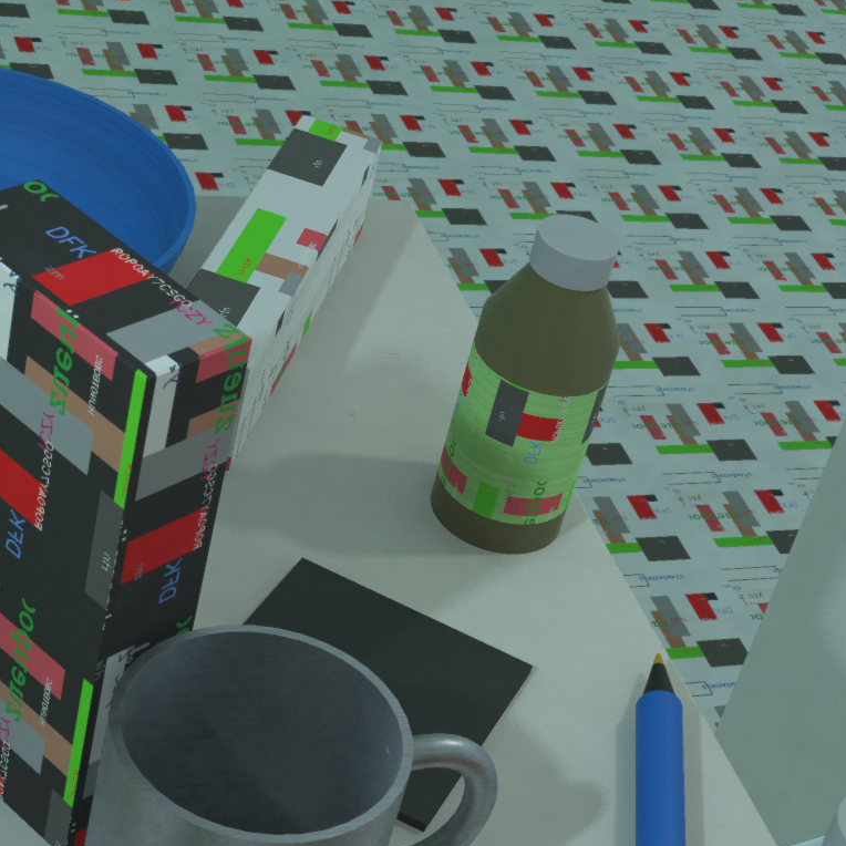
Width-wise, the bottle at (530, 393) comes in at 5.1 centimetres.
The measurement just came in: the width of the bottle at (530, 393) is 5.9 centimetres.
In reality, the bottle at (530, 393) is 5.9 centimetres wide.
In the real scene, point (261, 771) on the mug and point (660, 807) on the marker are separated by 15.7 centimetres, point to point.
